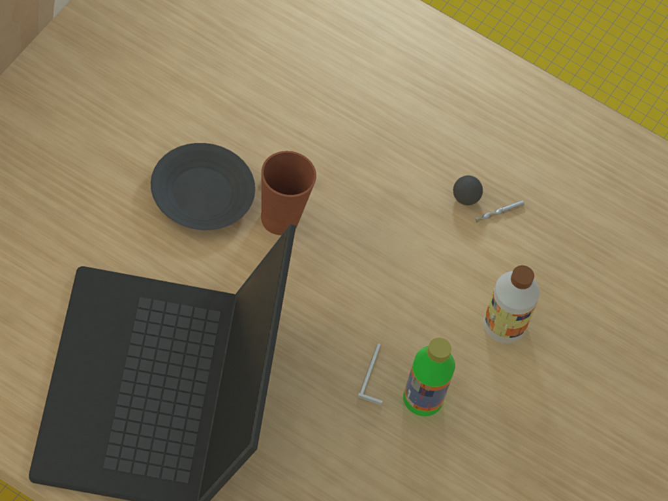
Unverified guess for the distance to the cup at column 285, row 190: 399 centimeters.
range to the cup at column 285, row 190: 325 centimeters
